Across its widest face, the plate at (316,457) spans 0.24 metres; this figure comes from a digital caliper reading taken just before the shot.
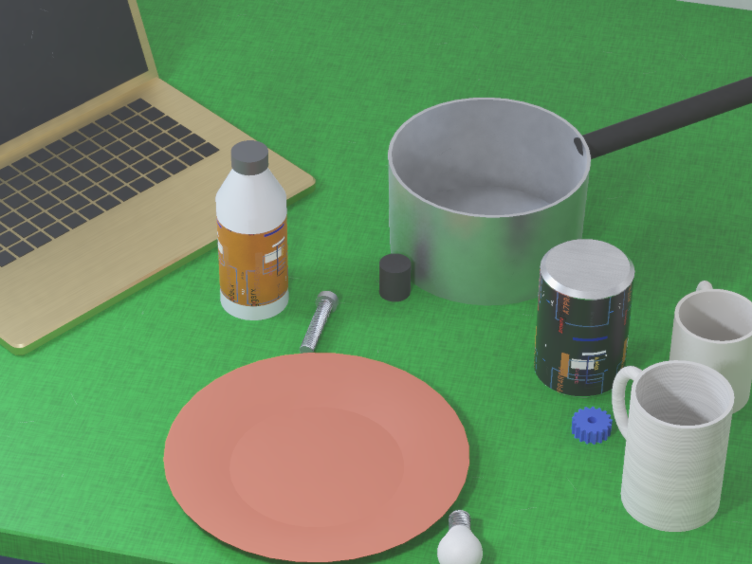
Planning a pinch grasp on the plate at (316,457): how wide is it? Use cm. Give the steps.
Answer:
True size ~ 24.0 cm (as stated)
So the width is 24.0 cm.
